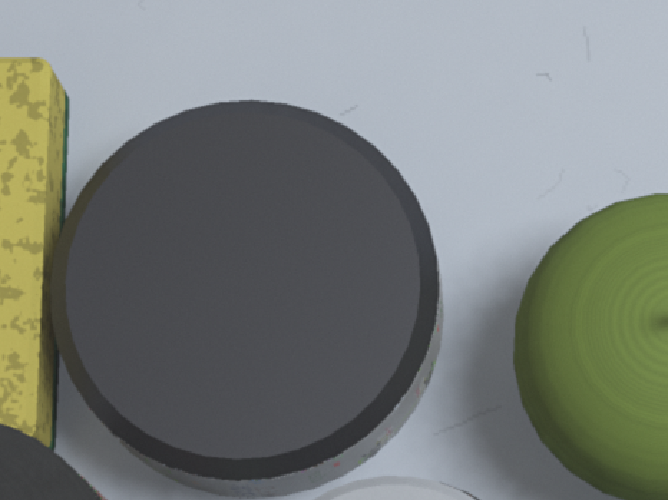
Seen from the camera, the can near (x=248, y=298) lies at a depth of 611 mm.
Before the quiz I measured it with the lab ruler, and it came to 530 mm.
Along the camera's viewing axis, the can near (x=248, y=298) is 530 mm out.
